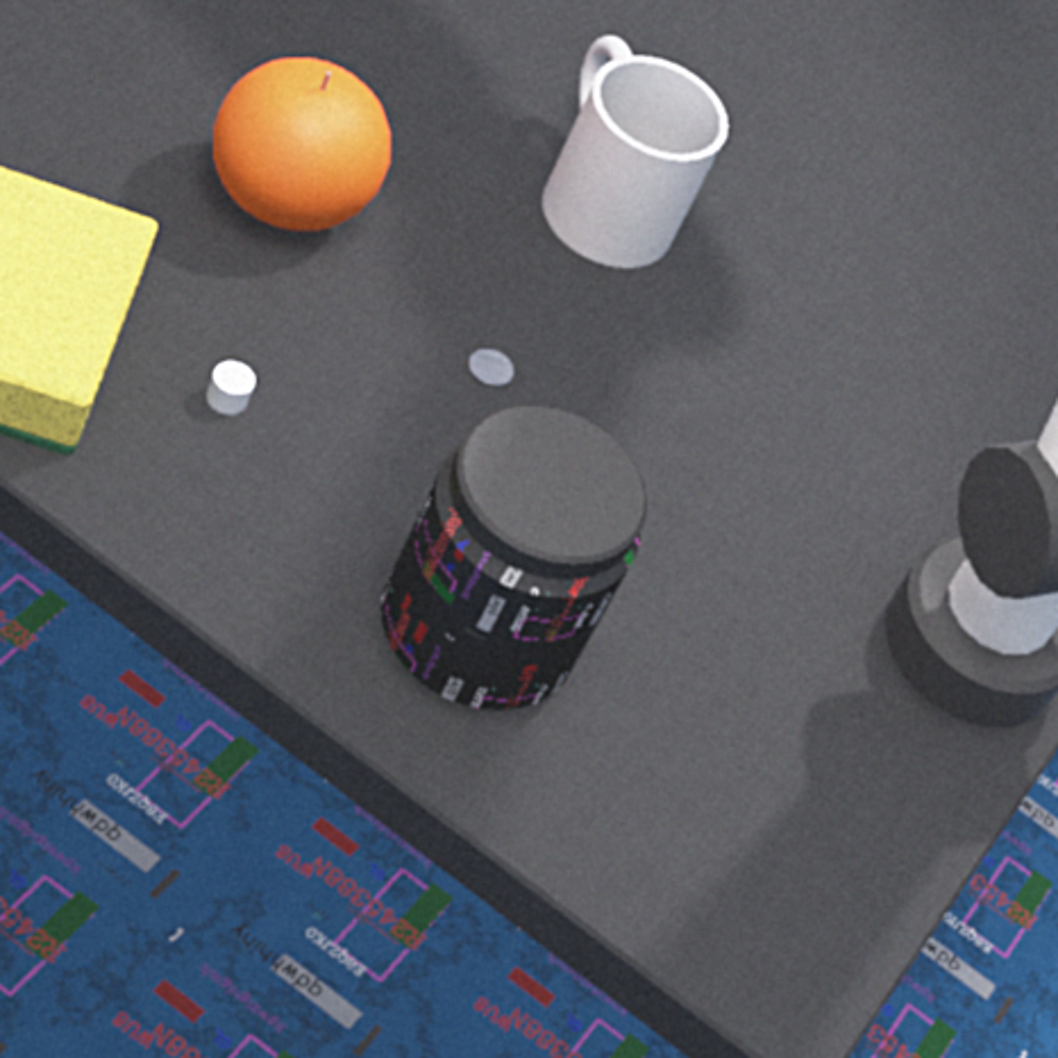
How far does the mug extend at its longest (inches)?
I make the mug about 3.9 inches.

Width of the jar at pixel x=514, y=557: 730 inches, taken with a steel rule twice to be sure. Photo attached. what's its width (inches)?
I think there's been a mix-up: it looks like 3.3 inches, not 730 inches.

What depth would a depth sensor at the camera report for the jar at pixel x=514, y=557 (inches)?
Looks like 44.1 inches.

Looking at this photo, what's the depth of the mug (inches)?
Around 53.2 inches.

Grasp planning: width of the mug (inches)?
Somewhere near 2.6 inches.

